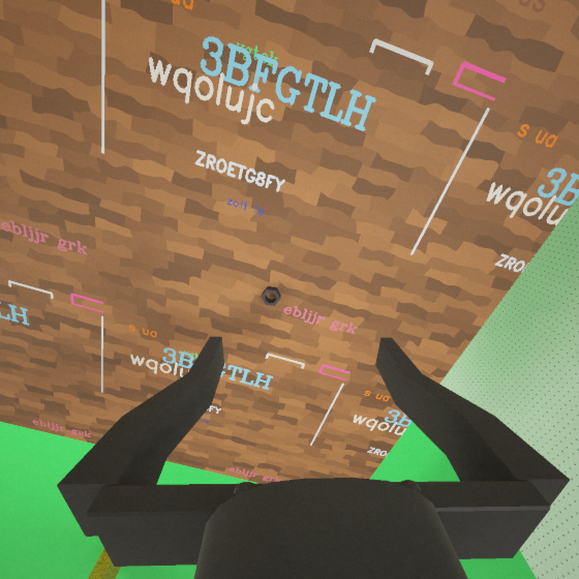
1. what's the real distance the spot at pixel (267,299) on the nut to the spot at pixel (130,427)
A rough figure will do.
17 centimetres
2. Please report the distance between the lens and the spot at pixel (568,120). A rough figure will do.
18 centimetres
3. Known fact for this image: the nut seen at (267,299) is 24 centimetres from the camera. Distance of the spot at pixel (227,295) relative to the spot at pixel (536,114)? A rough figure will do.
28 centimetres
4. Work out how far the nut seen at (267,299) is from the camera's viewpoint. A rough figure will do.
24 centimetres
